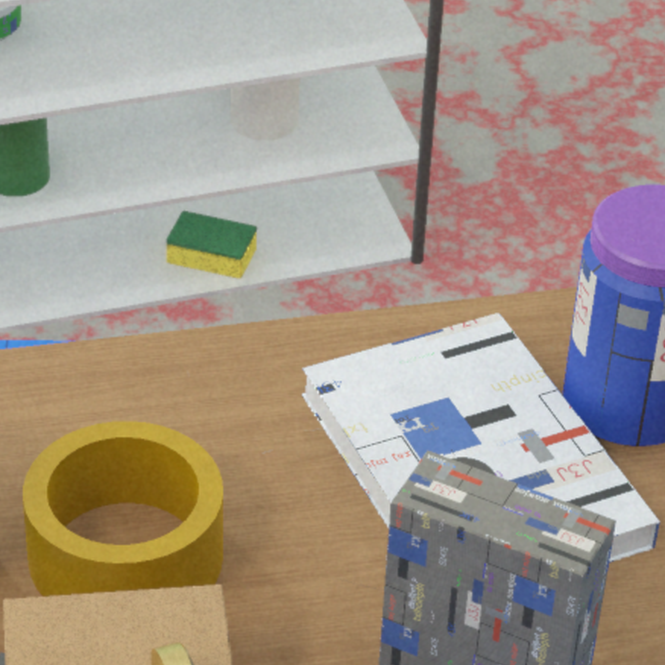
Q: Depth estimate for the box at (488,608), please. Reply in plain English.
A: 98.1 cm from the camera.
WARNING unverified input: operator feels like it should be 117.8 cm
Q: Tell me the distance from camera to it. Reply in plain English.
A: The camera is 98.1 cm from the box at (488,608).
